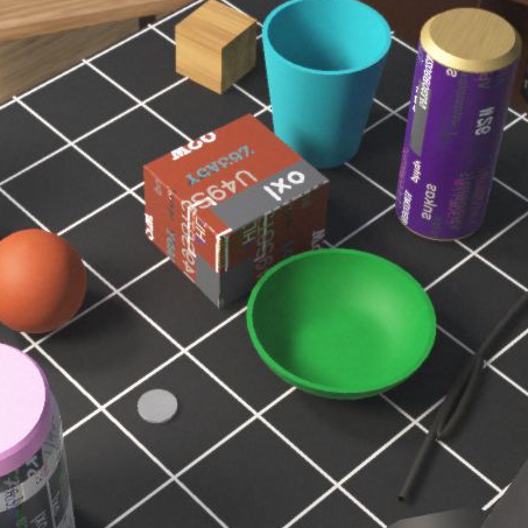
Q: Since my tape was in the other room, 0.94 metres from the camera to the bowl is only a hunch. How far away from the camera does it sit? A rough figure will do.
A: Around 0.73 metres.
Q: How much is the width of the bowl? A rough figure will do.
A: Looks like 0.1 metres.
